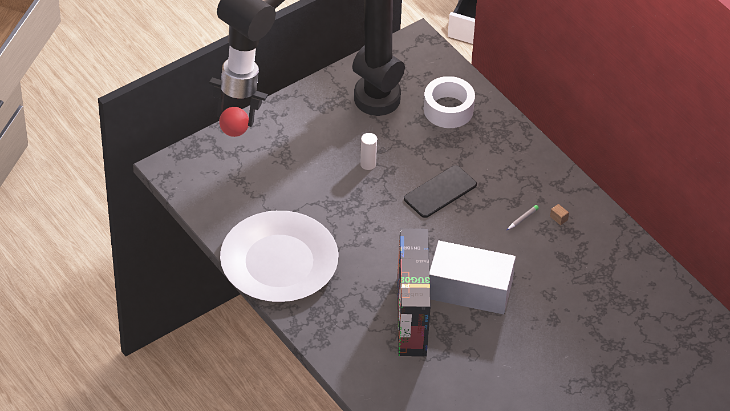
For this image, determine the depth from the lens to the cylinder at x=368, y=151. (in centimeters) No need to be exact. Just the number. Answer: 474
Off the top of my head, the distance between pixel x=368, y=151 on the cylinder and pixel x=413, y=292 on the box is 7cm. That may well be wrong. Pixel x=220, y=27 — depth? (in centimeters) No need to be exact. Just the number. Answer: 615
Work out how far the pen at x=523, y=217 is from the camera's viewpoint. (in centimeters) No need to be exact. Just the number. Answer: 470
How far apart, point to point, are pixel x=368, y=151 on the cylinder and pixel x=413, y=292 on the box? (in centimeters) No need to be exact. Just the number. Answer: 48
